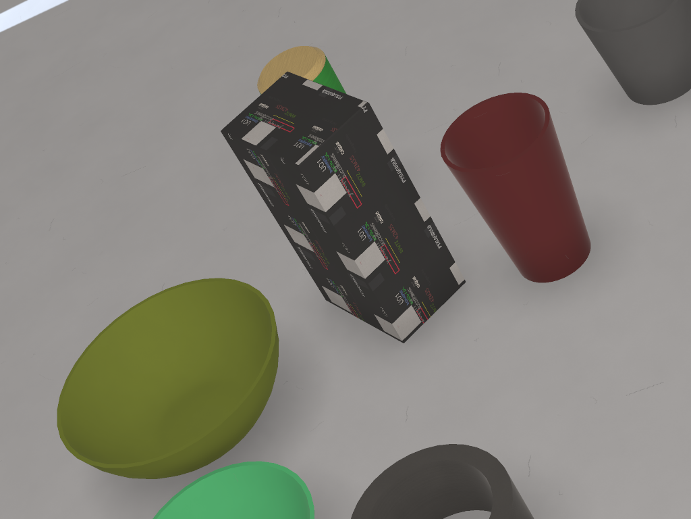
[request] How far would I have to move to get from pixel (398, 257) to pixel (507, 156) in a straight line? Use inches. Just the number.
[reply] 3.9
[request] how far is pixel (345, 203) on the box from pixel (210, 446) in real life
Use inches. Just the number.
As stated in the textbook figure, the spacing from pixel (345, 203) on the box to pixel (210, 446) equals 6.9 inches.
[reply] 6.9
